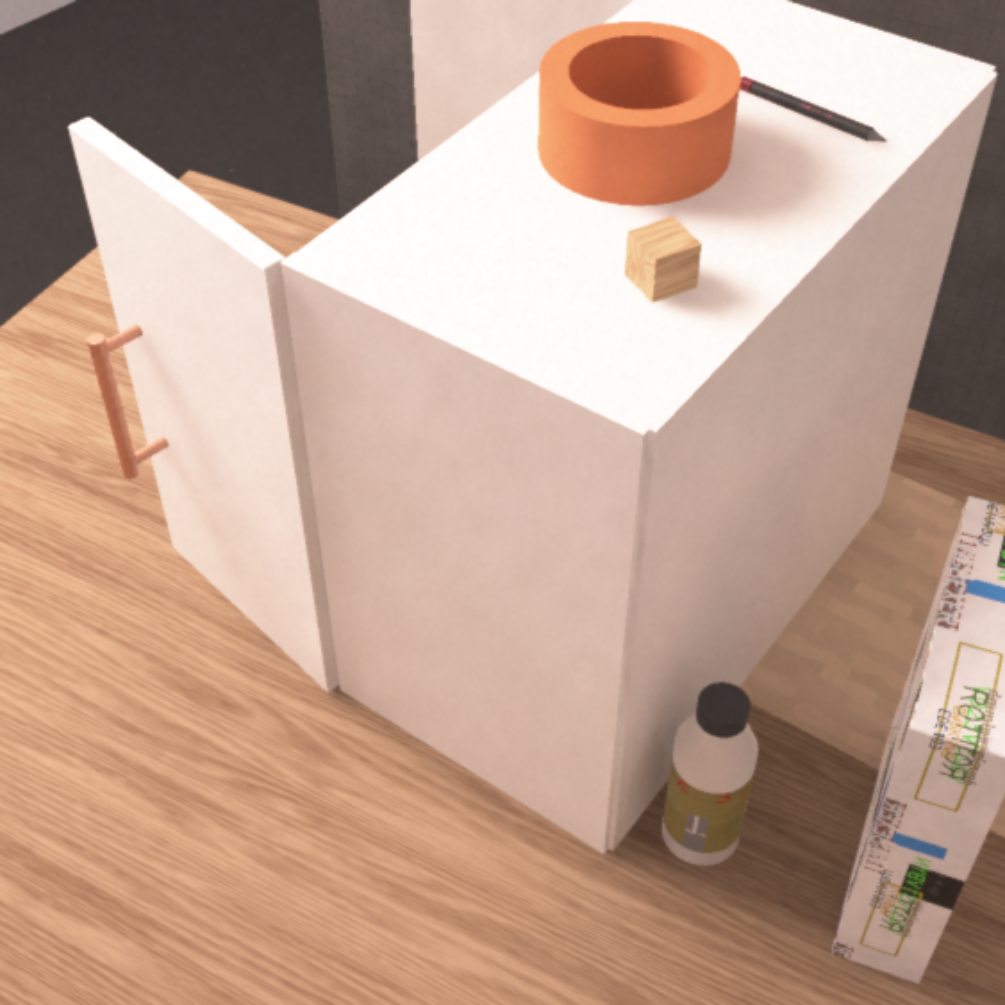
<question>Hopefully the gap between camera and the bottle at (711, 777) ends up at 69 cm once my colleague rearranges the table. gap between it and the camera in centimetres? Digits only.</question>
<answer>85.3</answer>
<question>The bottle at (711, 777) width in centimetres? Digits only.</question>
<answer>4.5</answer>
